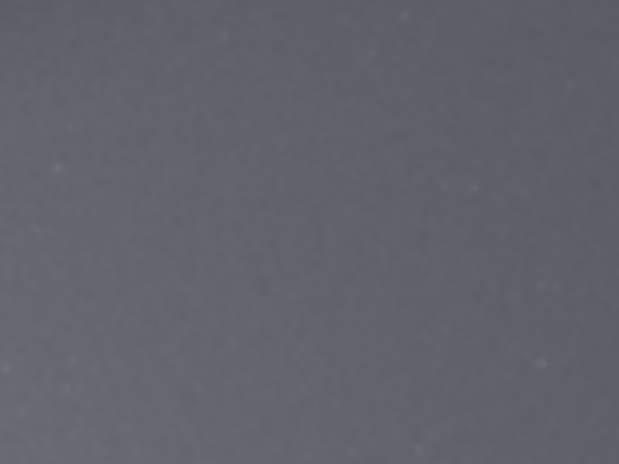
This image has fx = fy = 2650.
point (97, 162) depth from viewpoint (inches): 19.6
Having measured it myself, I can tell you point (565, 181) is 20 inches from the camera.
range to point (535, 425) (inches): 19.6
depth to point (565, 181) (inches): 20
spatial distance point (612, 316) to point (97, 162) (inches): 4
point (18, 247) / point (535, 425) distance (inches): 4.1
